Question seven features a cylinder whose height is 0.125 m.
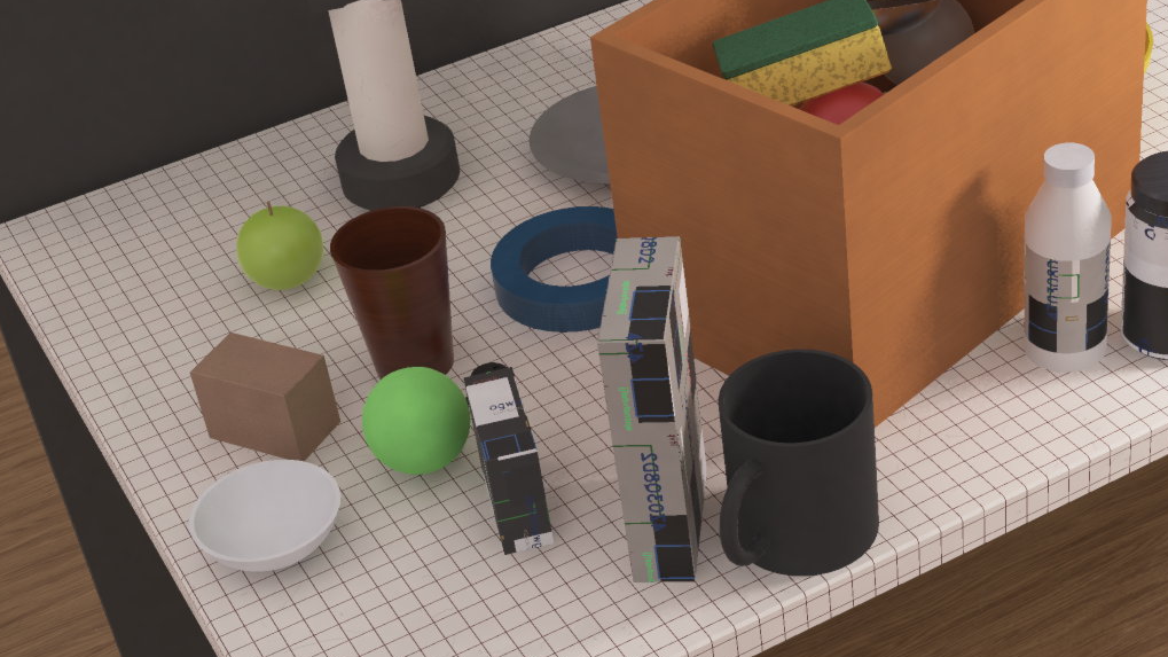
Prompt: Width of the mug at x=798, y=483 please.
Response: around 0.085 m

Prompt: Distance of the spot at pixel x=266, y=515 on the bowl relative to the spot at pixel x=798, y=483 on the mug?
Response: around 0.345 m

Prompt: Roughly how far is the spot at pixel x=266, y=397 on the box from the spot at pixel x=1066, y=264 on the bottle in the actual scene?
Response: around 0.5 m

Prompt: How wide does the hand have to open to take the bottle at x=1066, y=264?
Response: around 0.051 m

